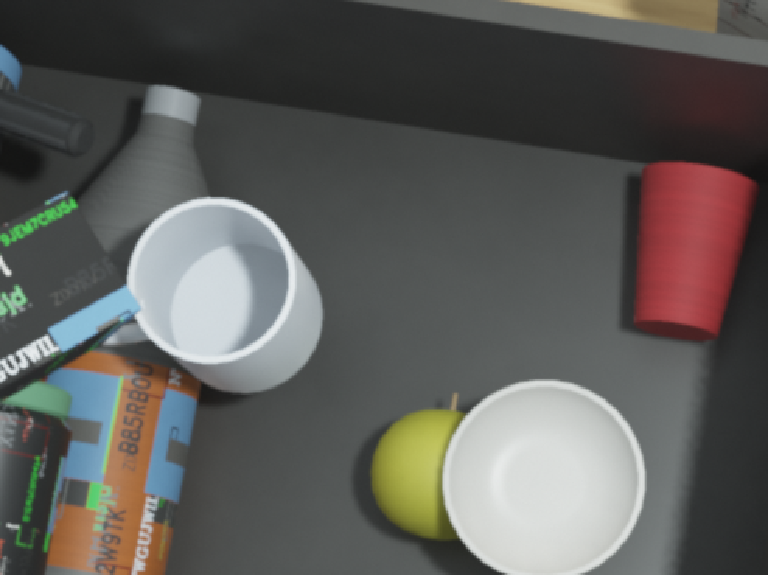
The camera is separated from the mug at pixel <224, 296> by 1.28m.
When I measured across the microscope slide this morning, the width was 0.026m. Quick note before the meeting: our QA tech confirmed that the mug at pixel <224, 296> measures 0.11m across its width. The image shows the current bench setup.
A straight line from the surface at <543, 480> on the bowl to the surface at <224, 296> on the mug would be 0.21m long.
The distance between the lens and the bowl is 1.36m.
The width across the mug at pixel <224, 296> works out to 0.11m.
